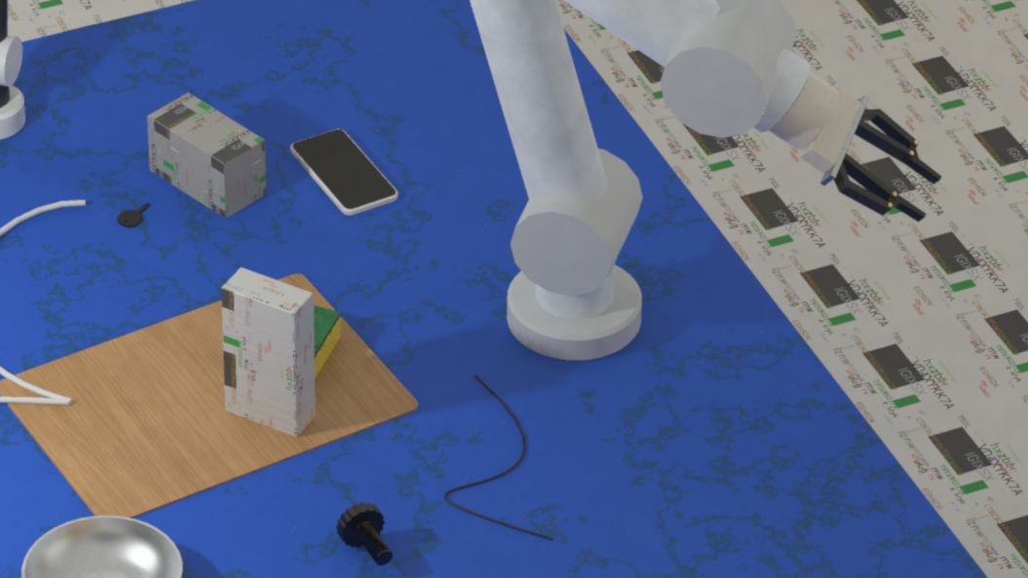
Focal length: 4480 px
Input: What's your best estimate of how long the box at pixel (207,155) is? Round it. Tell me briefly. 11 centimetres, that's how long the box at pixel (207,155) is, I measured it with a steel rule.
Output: Using the given value, 11 centimetres.
